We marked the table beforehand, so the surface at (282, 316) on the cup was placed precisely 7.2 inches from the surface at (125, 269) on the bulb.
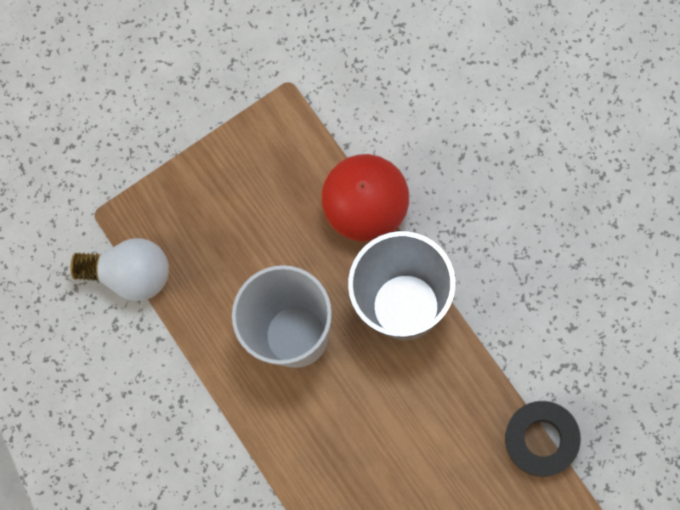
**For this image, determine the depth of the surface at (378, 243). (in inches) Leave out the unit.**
53.3

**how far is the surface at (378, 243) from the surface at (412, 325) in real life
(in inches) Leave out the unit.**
5.4

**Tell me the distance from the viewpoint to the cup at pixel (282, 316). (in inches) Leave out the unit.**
57.7

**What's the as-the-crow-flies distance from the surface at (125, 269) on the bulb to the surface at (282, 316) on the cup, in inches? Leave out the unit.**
7.2

